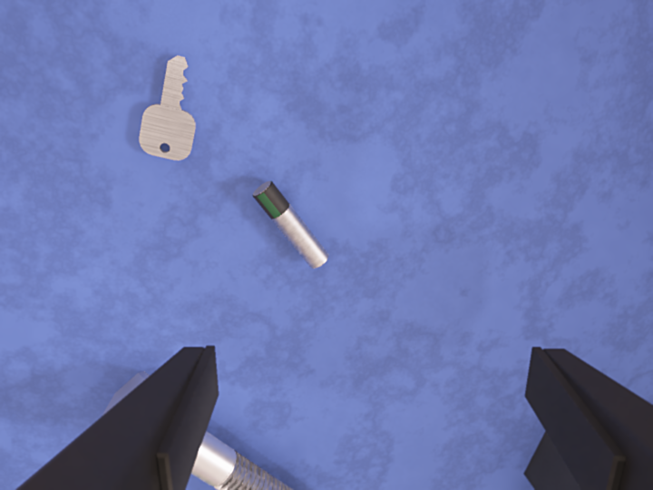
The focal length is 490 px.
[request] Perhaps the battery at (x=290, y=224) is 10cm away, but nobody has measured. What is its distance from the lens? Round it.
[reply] about 21cm
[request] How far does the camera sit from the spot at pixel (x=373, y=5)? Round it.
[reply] about 20cm
